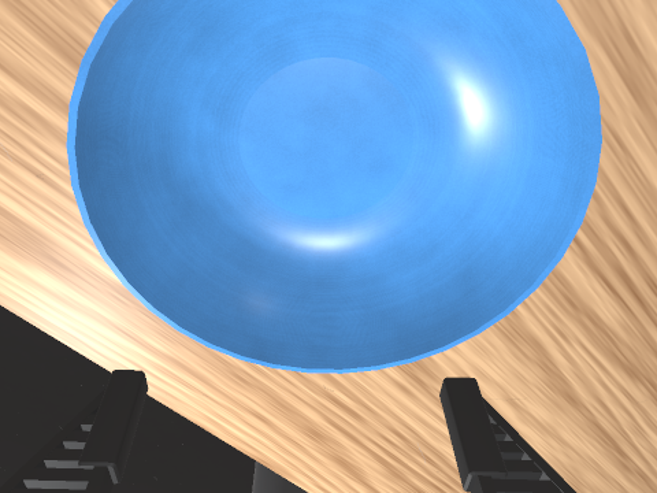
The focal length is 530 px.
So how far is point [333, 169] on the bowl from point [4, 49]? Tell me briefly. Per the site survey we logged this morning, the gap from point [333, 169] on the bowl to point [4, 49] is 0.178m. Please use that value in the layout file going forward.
0.178m
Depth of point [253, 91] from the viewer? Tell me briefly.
Depth: 0.263m.
